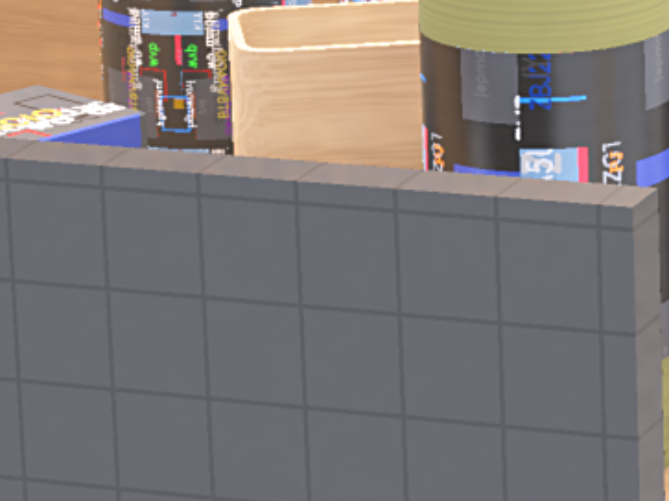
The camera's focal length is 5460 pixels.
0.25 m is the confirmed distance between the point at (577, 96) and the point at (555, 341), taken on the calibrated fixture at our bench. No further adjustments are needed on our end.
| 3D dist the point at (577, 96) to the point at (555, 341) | 0.25 m |
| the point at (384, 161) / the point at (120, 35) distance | 0.13 m |
